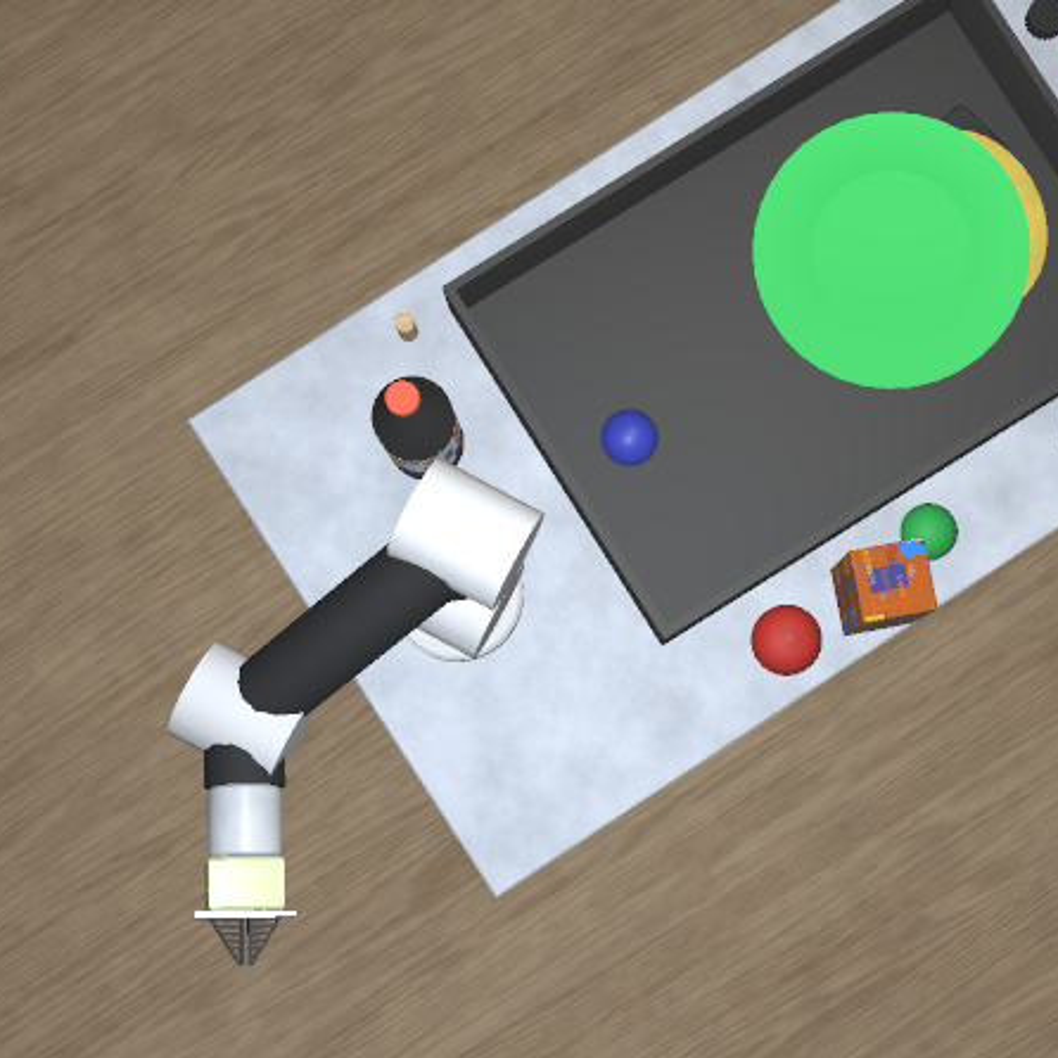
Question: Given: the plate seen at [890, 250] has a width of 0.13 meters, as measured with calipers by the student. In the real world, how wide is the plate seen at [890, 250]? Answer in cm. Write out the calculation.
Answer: True size ≈ 13.0 cm (as stated)
There's nothing to calculate: the width is 13.0 cm.
